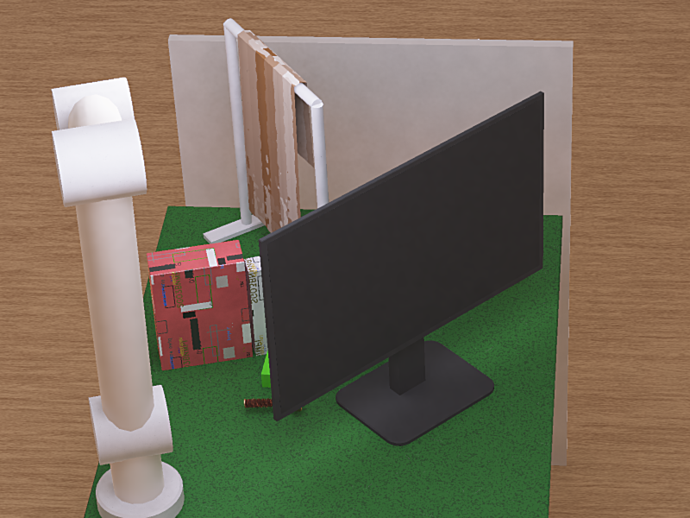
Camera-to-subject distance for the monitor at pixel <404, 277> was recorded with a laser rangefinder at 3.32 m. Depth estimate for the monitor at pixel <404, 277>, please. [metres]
Based on your figure, 3.32 m.
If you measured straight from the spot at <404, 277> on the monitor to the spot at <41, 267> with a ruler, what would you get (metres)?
I get 1.76 m.
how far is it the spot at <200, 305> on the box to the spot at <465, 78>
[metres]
I get 0.68 m.
